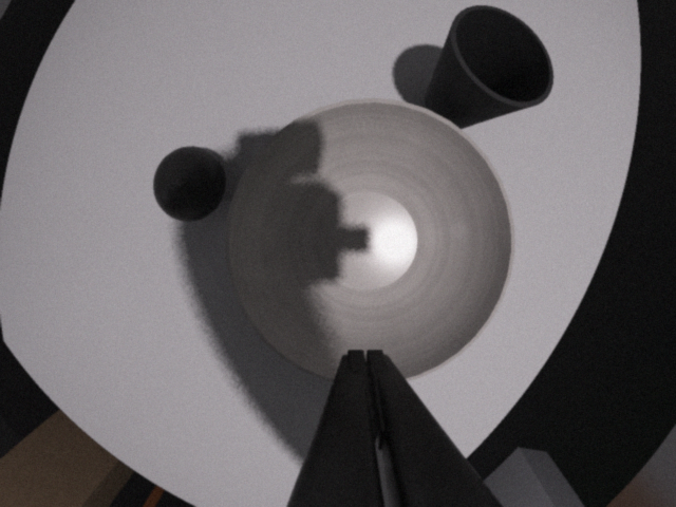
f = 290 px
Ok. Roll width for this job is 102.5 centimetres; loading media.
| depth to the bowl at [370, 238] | 21.6 centimetres |
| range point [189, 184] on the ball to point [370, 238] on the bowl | 13.5 centimetres |
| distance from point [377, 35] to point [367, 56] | 2.5 centimetres |
